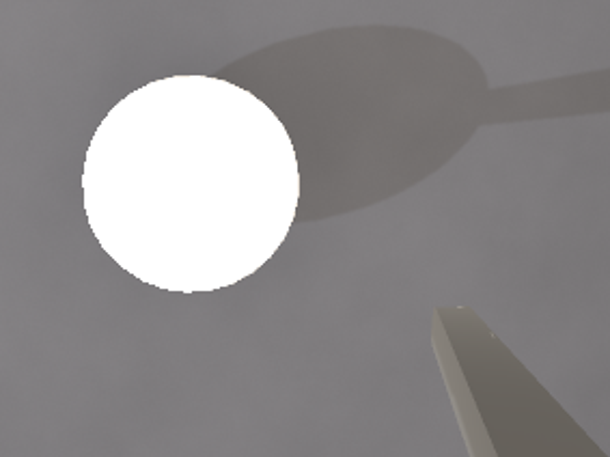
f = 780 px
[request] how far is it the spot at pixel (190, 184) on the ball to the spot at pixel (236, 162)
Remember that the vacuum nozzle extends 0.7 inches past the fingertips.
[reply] ~0.5 inches.
